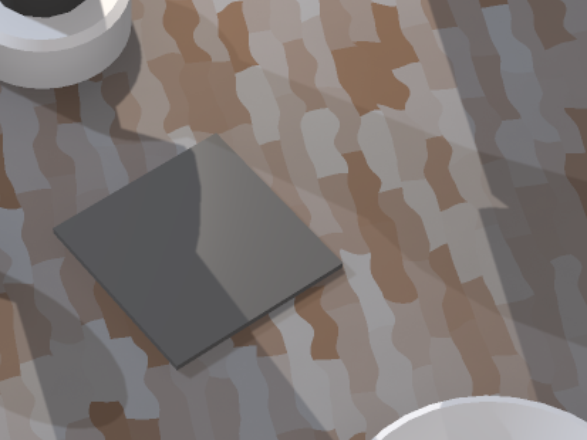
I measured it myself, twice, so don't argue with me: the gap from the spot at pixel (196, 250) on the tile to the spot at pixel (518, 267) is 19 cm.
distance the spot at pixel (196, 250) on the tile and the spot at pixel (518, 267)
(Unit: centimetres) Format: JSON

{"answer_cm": 19}

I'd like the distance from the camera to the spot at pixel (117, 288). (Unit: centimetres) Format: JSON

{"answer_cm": 149.8}

